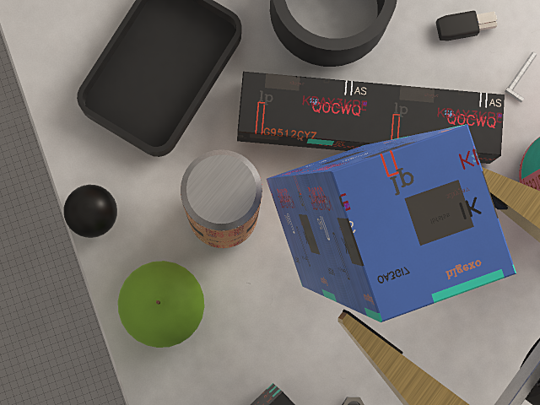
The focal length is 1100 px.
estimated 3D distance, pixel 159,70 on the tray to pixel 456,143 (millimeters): 392
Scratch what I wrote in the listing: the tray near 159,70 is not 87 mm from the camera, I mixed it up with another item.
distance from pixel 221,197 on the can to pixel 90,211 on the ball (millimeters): 135
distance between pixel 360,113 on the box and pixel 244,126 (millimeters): 87
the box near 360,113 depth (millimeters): 817
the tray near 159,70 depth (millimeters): 851
